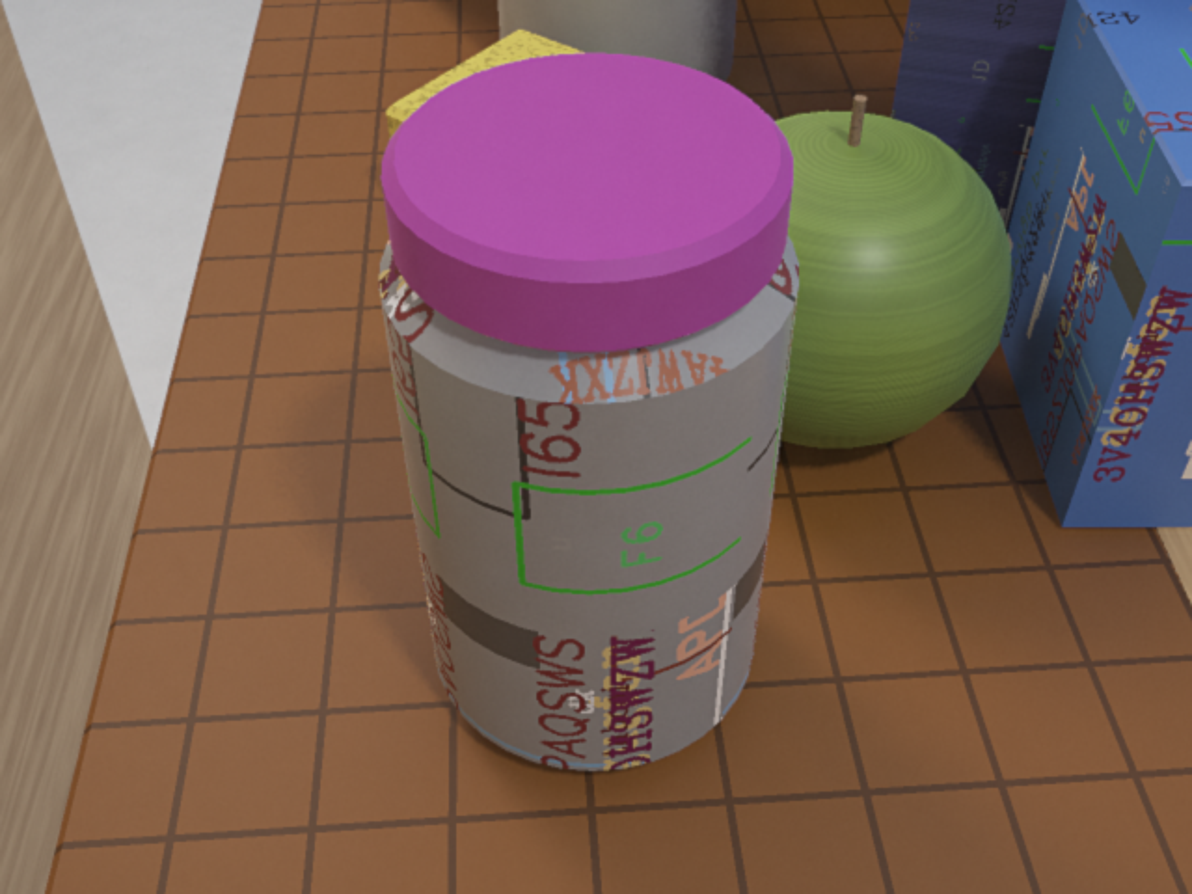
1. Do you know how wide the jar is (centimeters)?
5.8
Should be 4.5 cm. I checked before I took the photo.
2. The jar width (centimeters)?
4.5
